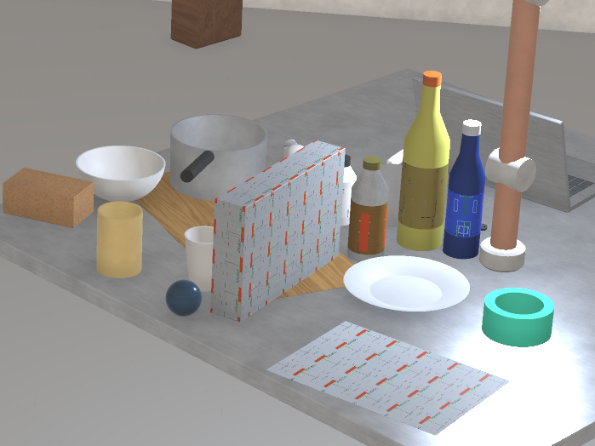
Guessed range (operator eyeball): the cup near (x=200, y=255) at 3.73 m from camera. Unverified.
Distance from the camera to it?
3.45 m
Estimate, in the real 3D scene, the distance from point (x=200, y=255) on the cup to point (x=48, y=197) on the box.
0.36 m
